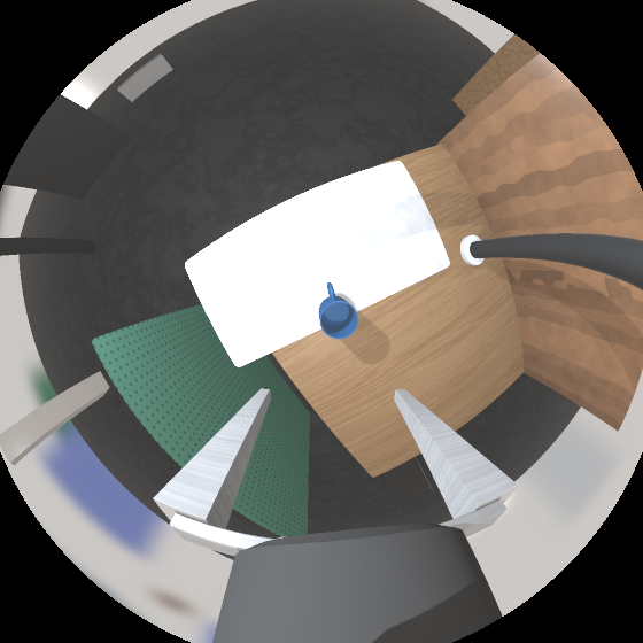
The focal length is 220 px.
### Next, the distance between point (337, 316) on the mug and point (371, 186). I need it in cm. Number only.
35.1

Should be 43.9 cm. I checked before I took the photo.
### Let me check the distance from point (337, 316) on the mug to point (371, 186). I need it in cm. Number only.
43.9

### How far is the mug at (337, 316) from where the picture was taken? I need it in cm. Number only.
66.5

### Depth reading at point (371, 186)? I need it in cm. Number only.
58.7

